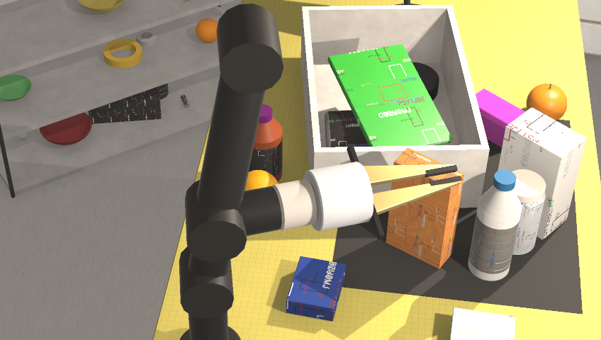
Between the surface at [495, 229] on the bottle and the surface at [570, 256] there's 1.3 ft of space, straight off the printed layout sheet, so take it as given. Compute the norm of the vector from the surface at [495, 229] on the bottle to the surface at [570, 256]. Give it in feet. 1.3
